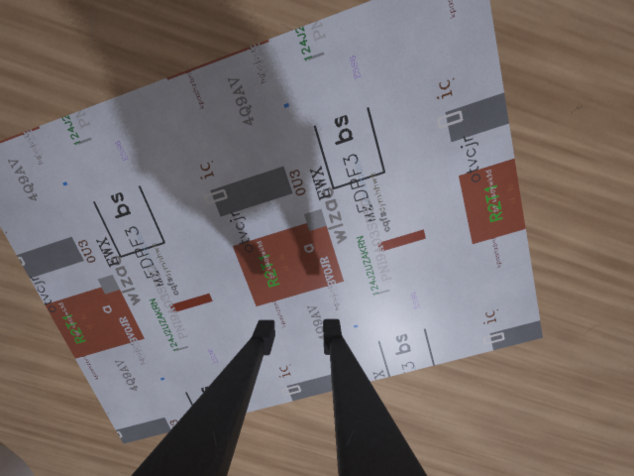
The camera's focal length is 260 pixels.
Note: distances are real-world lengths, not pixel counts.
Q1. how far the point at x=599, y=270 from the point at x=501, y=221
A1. ~68 mm

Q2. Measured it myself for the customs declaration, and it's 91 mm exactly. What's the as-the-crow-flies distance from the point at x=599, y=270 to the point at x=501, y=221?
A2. 91 mm

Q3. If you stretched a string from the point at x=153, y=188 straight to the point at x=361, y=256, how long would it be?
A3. ~170 mm

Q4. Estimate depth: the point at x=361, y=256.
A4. ~208 mm

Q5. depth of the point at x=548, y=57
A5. ~176 mm

